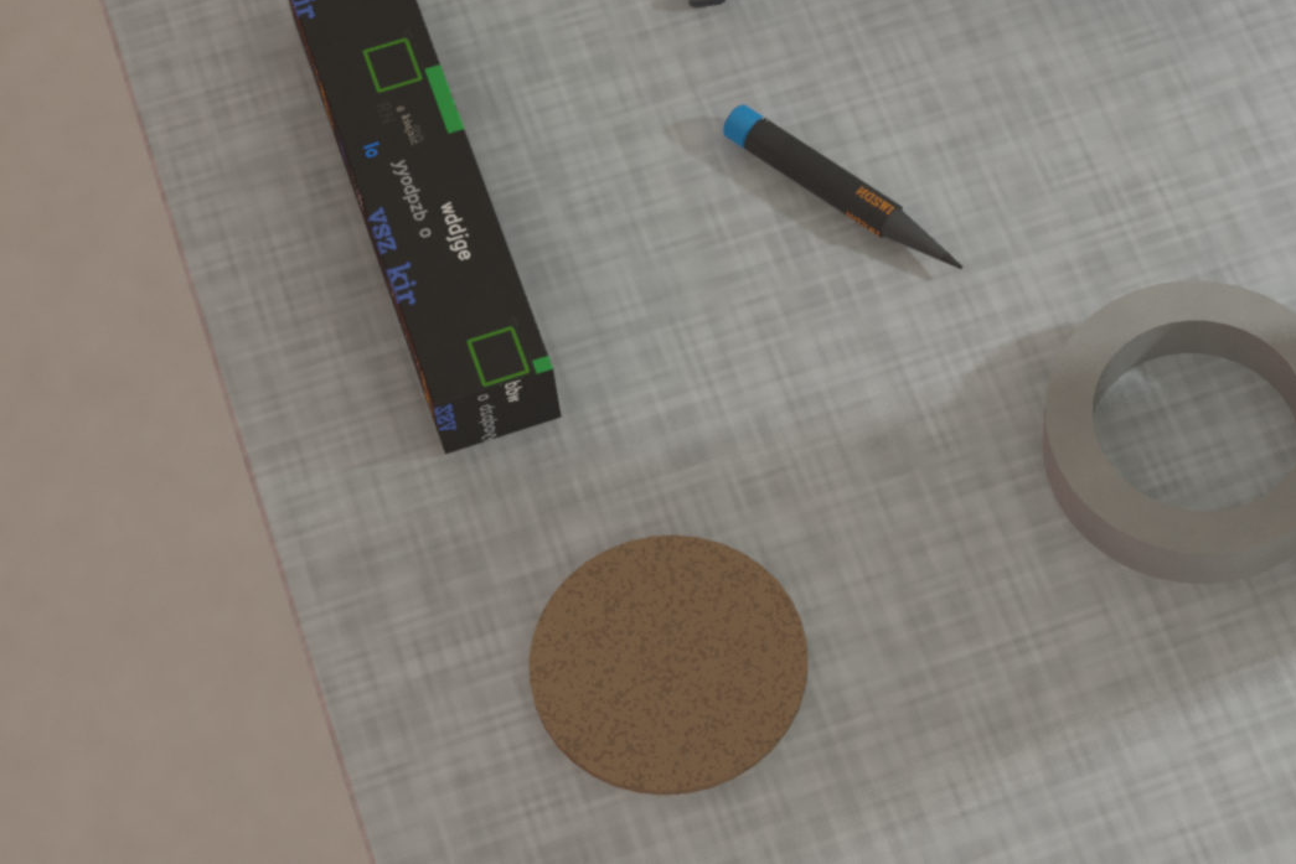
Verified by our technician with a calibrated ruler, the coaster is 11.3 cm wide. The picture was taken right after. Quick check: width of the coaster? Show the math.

Real size = 11.3 cm, as given
Answer: 11.3 cm
